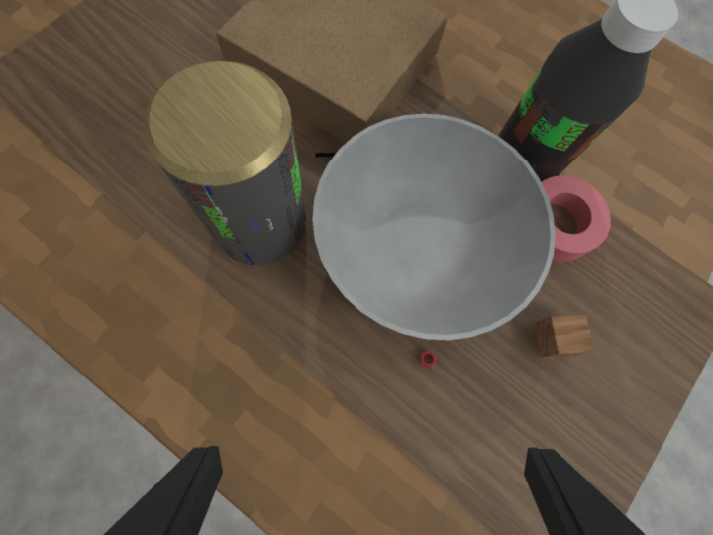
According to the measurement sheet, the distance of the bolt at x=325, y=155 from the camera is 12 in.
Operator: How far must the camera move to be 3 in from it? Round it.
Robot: 9 in.
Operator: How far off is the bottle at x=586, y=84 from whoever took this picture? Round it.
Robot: 9 in.
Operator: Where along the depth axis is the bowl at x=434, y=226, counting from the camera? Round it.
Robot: 12 in.
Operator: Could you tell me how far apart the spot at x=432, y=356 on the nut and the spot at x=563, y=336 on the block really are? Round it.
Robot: 3 in.
